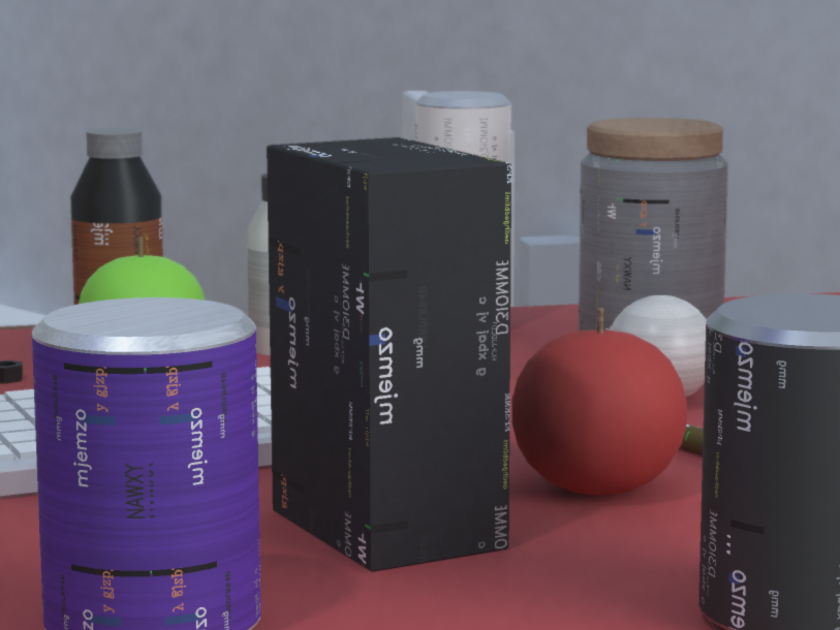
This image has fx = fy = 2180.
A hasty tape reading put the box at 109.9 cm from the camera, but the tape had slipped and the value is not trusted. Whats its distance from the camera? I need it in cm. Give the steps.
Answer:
Physical size: about 17.2 cm
Opposite edges: (388, 137), (395, 567)
Apparent size = sqrt((395 - 388)^2 + (567 - 137)^2) = 430 px
Depth = focal length * physical size / apparent size = 2180 * 17.2 / 430 = 87.2 cm
